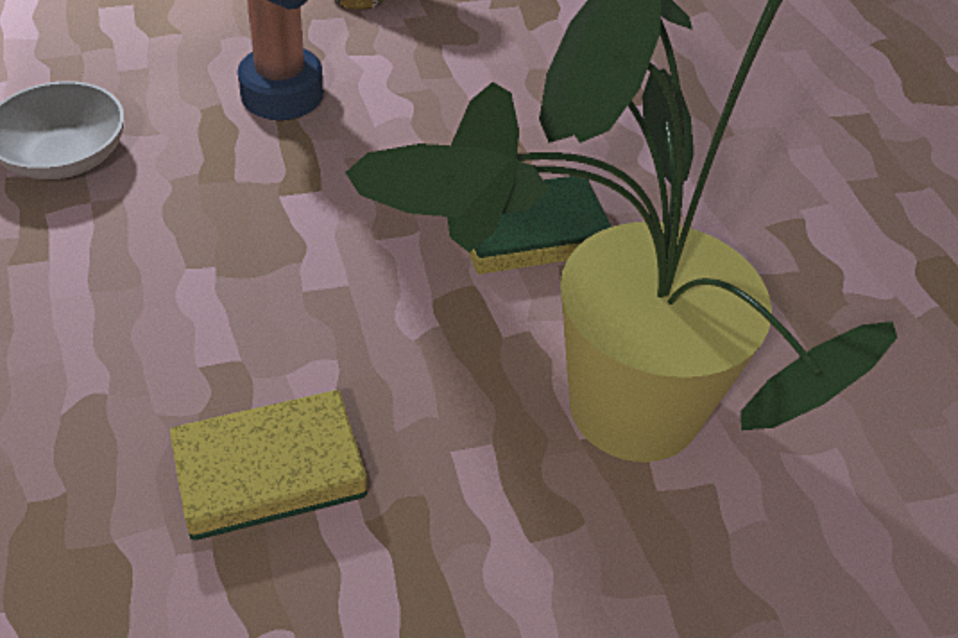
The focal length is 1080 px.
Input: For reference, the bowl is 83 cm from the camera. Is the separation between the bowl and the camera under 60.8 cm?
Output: No
